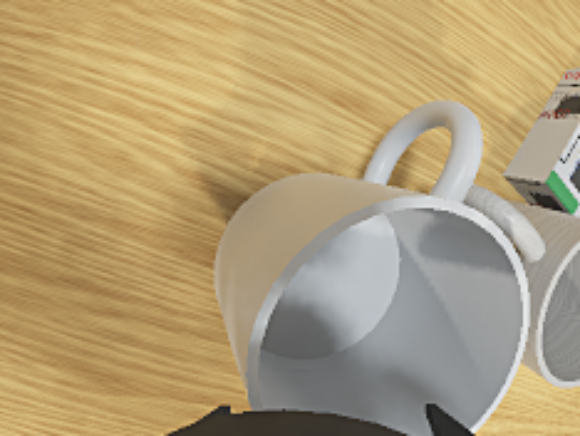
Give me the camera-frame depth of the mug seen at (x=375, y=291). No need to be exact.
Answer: ~21 cm.
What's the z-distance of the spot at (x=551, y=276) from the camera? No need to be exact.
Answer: ~14 cm.
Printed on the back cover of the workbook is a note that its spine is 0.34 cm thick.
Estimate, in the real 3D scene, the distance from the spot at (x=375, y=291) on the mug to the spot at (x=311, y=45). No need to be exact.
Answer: ~12 cm.
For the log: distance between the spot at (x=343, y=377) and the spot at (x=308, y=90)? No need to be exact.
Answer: ~13 cm.
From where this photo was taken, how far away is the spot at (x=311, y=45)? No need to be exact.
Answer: ~19 cm.
